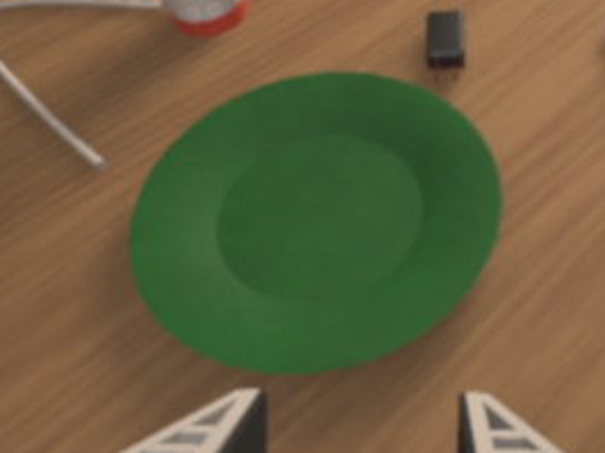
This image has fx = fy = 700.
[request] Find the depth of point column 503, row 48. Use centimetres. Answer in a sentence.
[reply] Point column 503, row 48 has a depth from the camera of 46.2 cm.
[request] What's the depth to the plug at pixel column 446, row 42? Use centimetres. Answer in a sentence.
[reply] The plug at pixel column 446, row 42 has a depth from the camera of 45.3 cm.
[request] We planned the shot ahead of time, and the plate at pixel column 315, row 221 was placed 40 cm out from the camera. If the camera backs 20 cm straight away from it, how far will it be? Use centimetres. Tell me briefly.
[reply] Going by the figure you gave, it's 60 cm.
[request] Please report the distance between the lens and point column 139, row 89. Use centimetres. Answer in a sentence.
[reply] Measured from the camera, point column 139, row 89 is 50.3 cm away.
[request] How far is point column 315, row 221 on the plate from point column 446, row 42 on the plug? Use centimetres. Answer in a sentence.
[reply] Taking depth into account, point column 315, row 221 on the plate and point column 446, row 42 on the plug are 15.8 cm apart.
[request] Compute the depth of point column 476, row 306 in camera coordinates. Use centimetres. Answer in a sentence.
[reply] The range from the camera to point column 476, row 306 is 35.3 cm.
